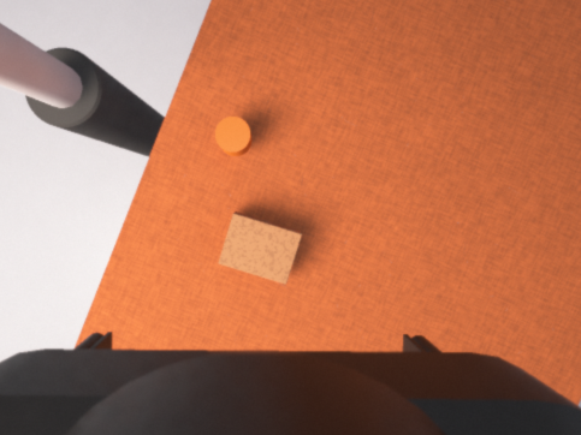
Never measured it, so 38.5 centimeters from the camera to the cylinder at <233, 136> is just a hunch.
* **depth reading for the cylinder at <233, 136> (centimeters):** 38.3
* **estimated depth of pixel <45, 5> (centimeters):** 102.4
